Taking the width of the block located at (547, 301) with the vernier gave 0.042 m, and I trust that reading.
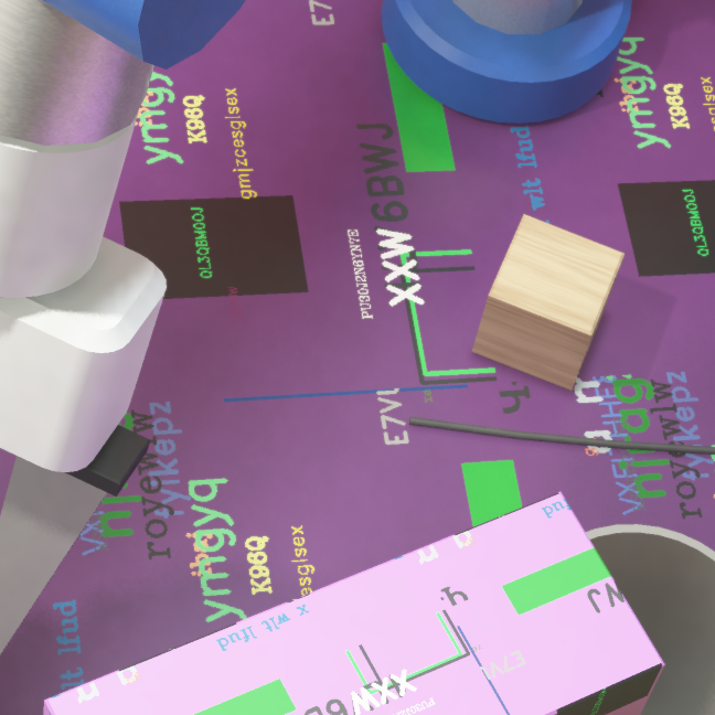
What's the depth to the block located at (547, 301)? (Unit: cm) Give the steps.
Actual size = 4.2 cm (given)
Edges: (495, 281), (598, 322)
Size in pixels = sqrt((598 - 495)**2 + (322 - 281)**2) = 111 px
Focal length ~ 2610 px
Depth = focal length * actual size / size in pixels = 2610 * 4.2 / 111 = 98.8 cm
